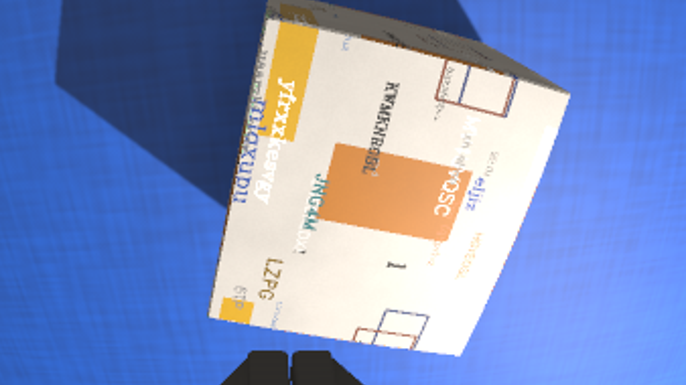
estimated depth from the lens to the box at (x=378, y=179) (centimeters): 18.4
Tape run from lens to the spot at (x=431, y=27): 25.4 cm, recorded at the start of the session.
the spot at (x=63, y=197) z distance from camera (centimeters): 27
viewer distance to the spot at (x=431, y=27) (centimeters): 25.4
